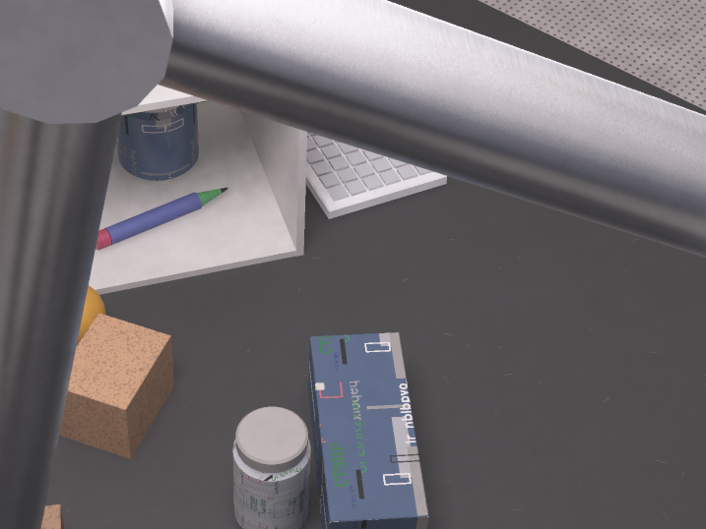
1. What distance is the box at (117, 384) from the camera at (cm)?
121.9 centimetres
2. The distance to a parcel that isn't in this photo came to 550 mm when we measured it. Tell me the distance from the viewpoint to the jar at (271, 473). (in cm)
113.8 centimetres
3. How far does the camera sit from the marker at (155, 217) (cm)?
141.9 centimetres
